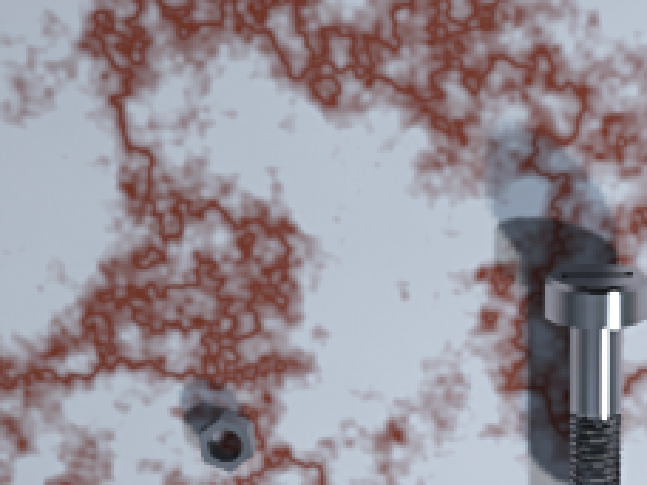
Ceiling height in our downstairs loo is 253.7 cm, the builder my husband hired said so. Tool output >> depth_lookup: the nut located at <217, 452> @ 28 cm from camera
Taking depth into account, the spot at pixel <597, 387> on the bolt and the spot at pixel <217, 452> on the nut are 7.8 cm apart.
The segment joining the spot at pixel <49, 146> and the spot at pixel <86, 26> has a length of 2.4 cm.
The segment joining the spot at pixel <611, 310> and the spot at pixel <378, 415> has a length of 5.6 cm.
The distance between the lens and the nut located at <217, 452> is 28 cm.
